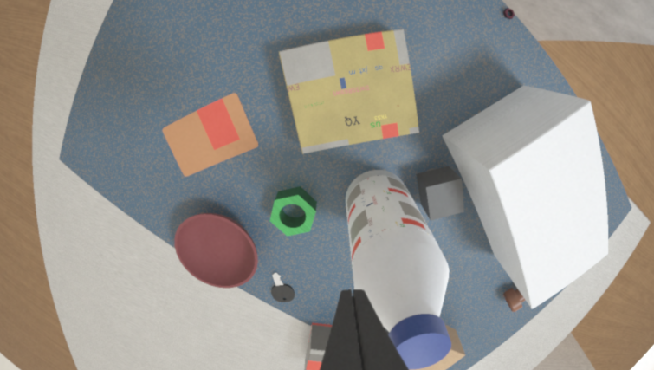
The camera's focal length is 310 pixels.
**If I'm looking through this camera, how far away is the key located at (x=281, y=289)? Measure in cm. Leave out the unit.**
33.2

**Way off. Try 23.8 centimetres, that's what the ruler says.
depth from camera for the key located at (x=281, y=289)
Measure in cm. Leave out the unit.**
23.8

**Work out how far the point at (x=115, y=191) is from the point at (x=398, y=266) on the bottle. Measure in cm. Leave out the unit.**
22.4

